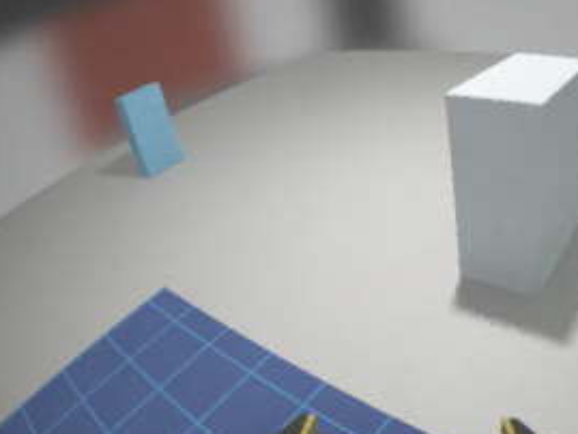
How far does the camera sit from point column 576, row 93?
1224 millimeters.
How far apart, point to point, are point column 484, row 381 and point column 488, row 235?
460 millimeters.
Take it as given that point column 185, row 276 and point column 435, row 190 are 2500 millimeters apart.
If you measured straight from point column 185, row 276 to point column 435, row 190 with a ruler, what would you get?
2500 millimeters.
